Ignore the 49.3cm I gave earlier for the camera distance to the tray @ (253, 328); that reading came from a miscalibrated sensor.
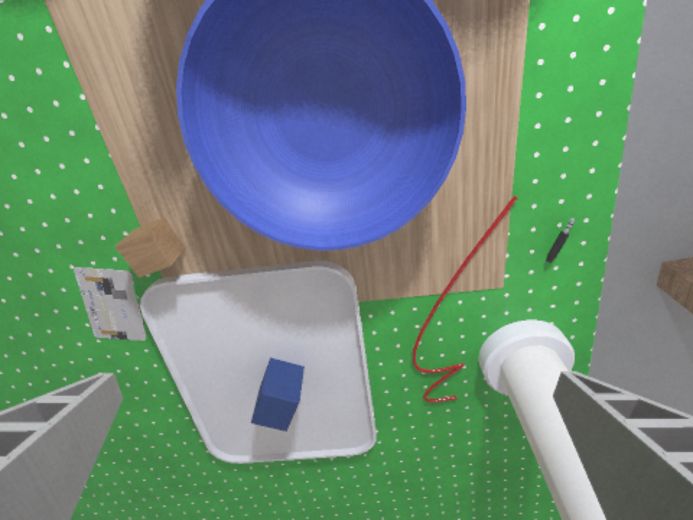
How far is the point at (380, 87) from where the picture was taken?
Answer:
Close to 27.6cm.
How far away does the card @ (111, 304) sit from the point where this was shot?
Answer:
About 37.8cm.
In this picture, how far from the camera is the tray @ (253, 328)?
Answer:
Close to 38.9cm.
